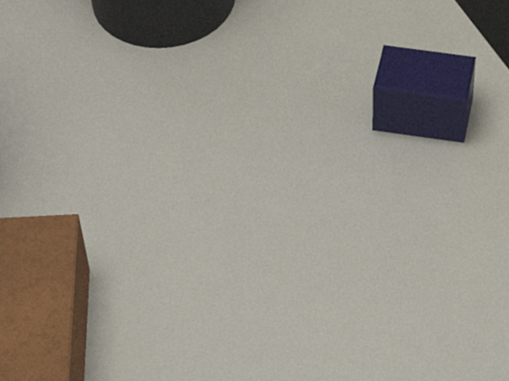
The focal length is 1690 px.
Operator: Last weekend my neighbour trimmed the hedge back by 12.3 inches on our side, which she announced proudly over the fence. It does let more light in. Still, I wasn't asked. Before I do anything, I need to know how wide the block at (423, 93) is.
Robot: About 1.6 inches
